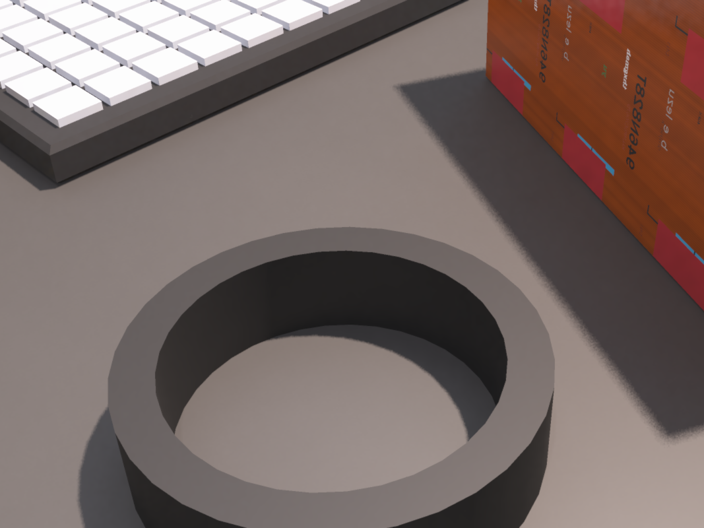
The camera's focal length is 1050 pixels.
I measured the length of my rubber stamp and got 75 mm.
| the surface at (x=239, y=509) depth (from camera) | 195 mm |
